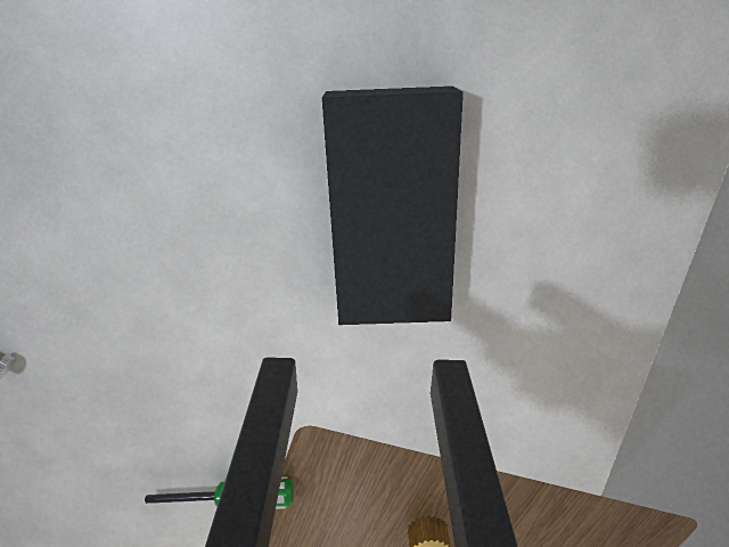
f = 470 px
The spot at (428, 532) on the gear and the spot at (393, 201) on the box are 12.5 inches apart.
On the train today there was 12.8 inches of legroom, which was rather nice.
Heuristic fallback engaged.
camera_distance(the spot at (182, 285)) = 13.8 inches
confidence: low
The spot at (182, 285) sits 12.9 inches from the camera.
